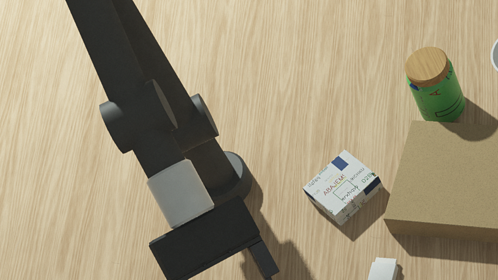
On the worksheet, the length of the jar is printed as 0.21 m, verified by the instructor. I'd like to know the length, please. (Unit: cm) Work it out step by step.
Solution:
Physical size ≈ 21.0 cm (your figure)
No estimate is needed, so the answer is 21.0 cm.
